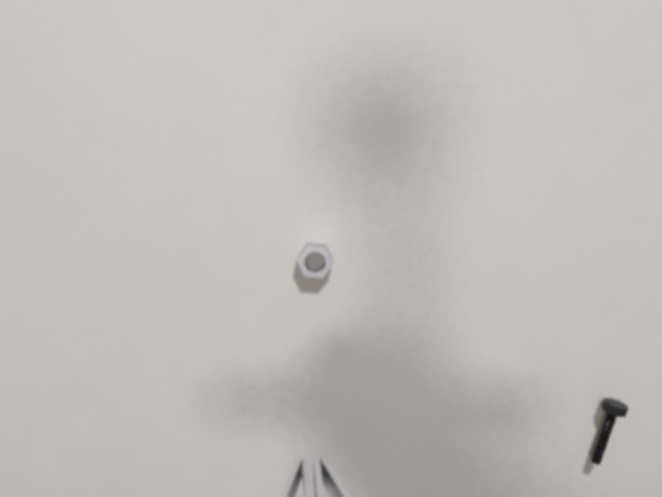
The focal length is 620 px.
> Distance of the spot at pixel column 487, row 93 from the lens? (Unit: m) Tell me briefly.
0.241 m or so.
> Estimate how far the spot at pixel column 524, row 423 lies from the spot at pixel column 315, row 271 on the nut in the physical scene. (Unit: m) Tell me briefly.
0.114 m
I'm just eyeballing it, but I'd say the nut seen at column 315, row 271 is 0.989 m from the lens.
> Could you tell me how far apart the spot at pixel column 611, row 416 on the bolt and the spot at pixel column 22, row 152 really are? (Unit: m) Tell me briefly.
Roughly 0.265 m in a straight line.
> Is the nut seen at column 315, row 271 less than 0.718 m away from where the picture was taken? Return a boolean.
true
